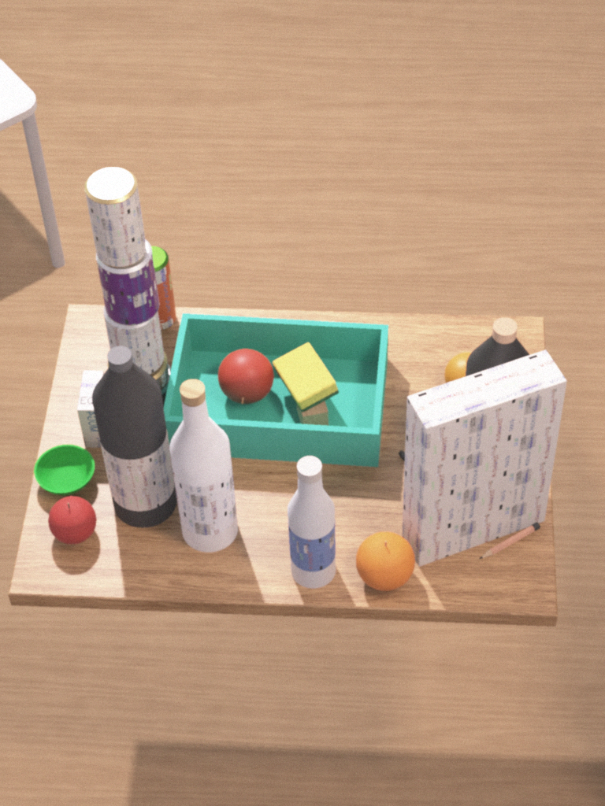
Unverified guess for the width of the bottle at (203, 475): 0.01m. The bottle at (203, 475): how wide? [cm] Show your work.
Distance from the camera: about 203.5 cm
Endpoints: (172, 469), (231, 461)
Apparent size = sqrt((231 - 172)^2 + (469 - 461)^2) = 60 px
Focal length: about 1600 px
True size = distance from the camera * apparent size / focal length = 203.5 * 60 / 1600 = 7.6 cm
